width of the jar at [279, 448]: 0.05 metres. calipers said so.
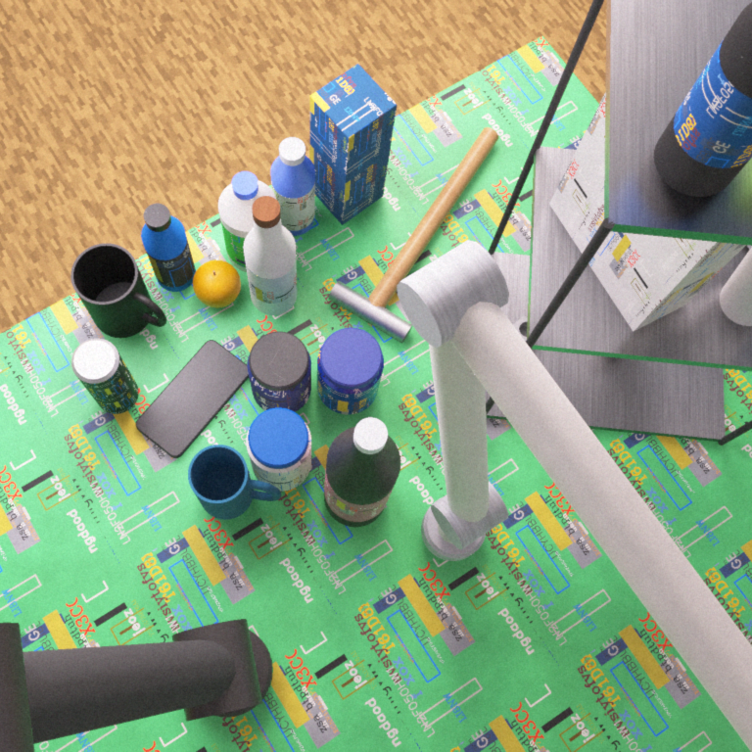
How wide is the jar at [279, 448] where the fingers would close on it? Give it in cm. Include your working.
Actual span = 5.0 cm (from the question)
There's nothing to calculate: the width is 5.0 cm.
